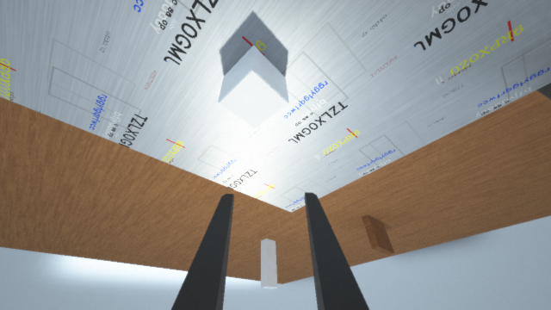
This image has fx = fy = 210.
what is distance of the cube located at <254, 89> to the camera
About 17.1 cm.

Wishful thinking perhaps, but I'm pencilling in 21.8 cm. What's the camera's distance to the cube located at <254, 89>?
The cube located at <254, 89> sits about 17.1 cm away.

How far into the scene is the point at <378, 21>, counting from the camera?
Its depth is about 17.7 cm.

